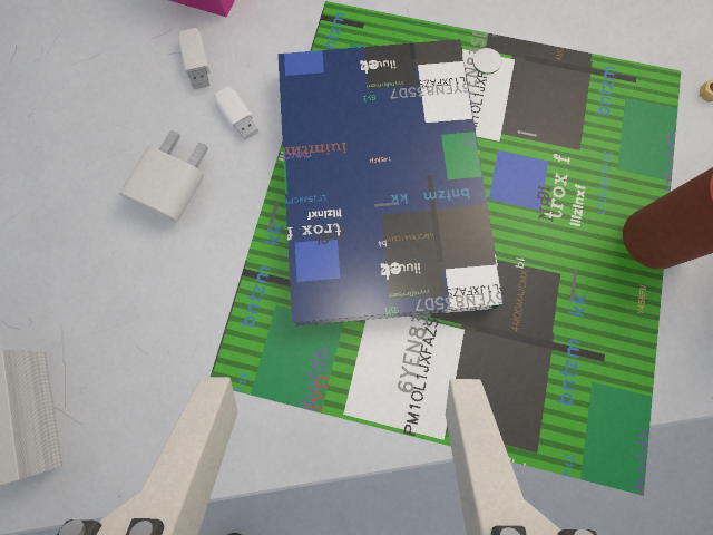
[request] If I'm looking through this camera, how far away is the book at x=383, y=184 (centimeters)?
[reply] 28.4cm
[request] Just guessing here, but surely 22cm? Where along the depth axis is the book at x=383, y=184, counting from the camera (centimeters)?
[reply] 28.4cm
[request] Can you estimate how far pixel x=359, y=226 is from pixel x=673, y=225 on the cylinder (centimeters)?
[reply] 17.8cm
